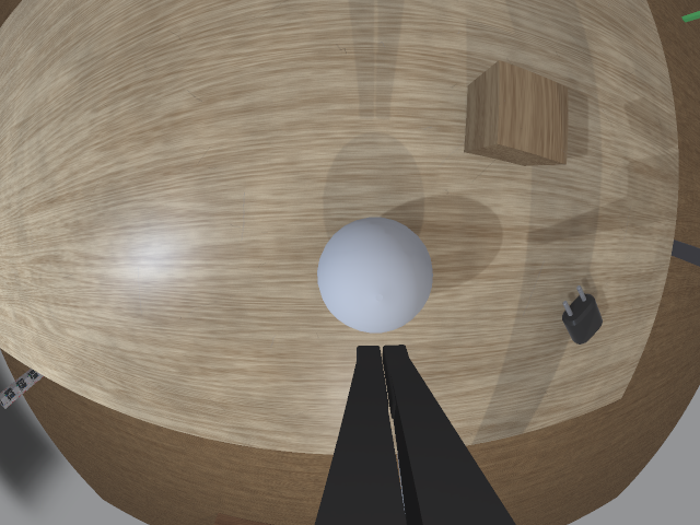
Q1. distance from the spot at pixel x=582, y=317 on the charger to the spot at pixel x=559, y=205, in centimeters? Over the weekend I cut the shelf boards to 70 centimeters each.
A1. Around 9.8 centimeters.

